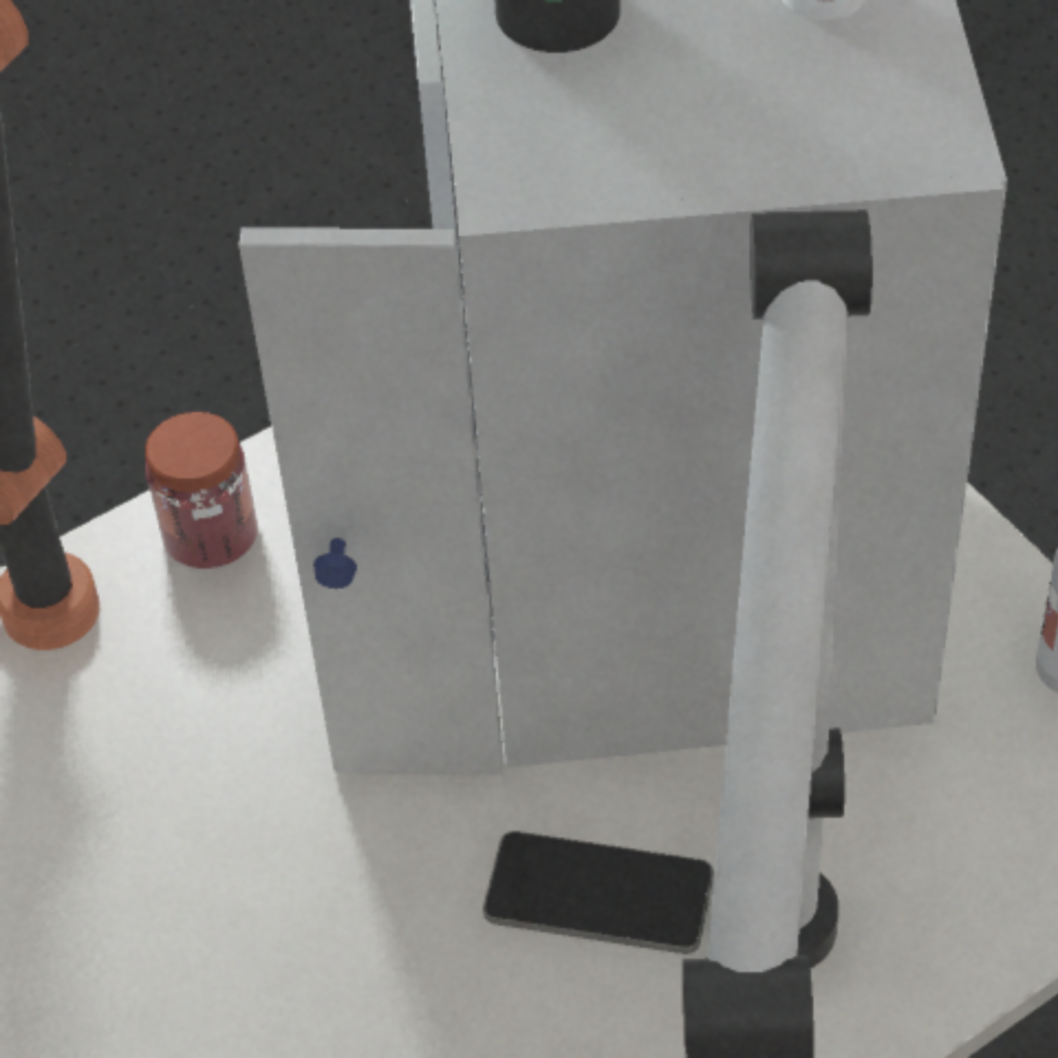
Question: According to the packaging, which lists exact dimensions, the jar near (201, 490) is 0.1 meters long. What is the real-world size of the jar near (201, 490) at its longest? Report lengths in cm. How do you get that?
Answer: Real size ≈ 10.0 cm (from the question)
There's nothing to calculate: the length is 10.0 cm.
